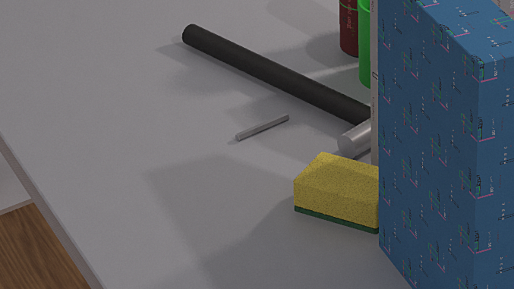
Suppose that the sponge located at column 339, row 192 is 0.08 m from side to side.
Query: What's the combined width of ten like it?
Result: That comes to 0.8 m.
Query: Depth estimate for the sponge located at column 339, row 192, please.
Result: 1.49 m from the camera.
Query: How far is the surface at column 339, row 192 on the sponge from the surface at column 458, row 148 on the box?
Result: Straight line: 0.24 m.
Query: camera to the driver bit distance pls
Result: 1.63 m.
